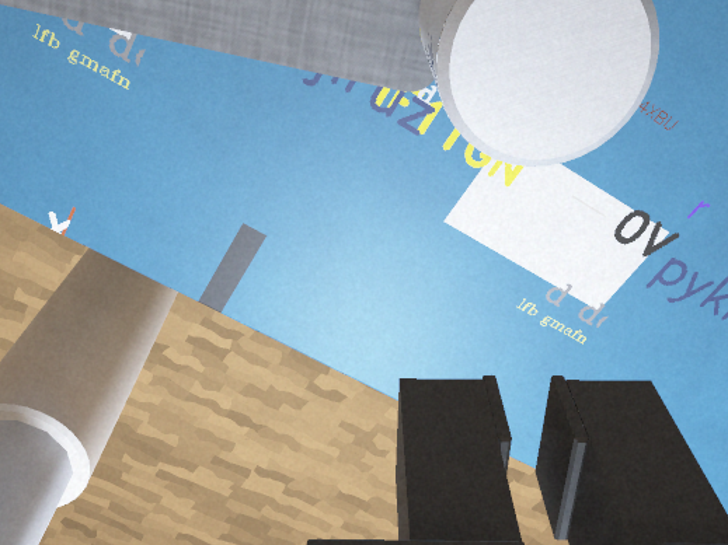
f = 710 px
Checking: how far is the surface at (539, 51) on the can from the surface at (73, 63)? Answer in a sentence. Measured in 3D, the distance from the surface at (539, 51) on the can to the surface at (73, 63) is 23 cm.
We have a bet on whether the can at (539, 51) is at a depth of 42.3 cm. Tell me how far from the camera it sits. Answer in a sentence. The can at (539, 51) sits 23.8 cm from the camera.
